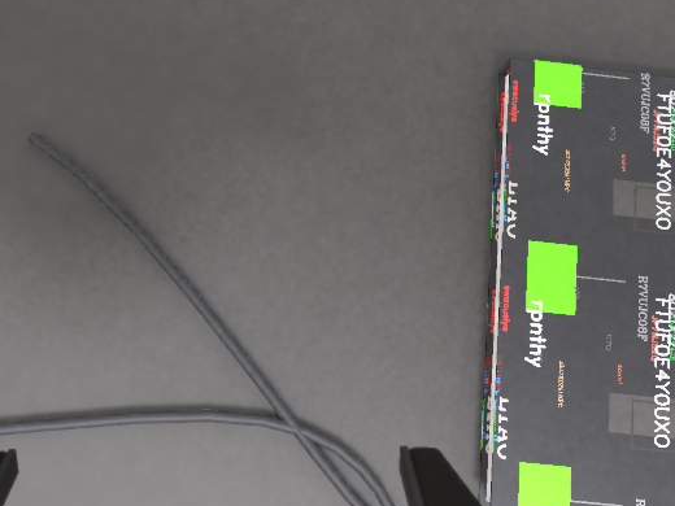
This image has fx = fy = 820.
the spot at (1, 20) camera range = 0.246 metres
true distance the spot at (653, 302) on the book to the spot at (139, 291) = 0.15 metres
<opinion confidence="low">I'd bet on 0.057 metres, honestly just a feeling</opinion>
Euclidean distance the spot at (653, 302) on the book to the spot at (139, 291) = 0.15 metres
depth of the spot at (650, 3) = 0.278 metres
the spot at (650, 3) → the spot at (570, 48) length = 0.033 metres
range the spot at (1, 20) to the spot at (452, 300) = 0.163 metres
